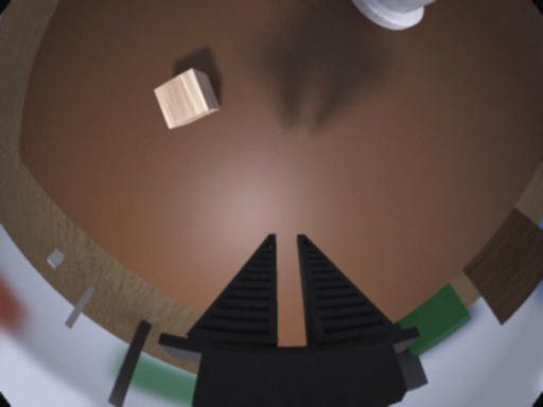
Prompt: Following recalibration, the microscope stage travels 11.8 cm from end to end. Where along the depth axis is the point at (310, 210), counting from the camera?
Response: 24.1 cm.

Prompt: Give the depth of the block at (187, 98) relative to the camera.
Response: Roughly 14.8 cm.

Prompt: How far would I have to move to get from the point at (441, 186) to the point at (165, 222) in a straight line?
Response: I'd say 39.1 cm.

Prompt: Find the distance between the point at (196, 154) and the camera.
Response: 21.1 cm from the camera.

